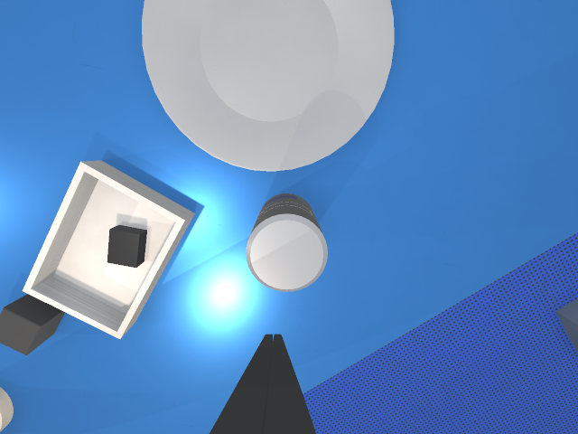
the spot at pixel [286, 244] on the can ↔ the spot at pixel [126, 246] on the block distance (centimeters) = 20.8
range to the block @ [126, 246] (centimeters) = 34
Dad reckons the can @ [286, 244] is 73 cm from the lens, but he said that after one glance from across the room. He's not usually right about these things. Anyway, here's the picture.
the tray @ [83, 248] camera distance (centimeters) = 36
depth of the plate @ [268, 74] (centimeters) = 31.9
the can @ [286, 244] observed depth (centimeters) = 23.7
